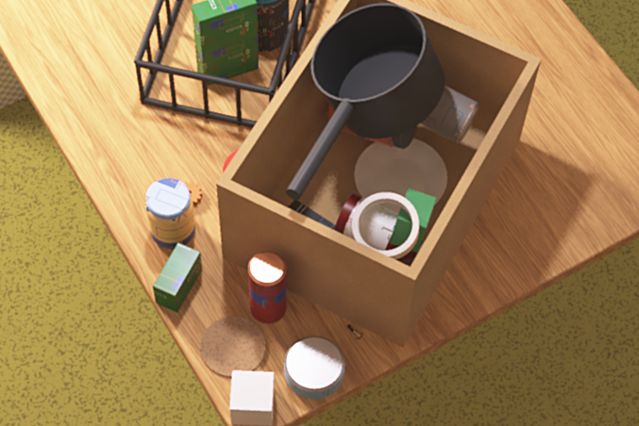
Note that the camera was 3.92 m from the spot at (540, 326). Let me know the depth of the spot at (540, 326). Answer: 3.92 m.
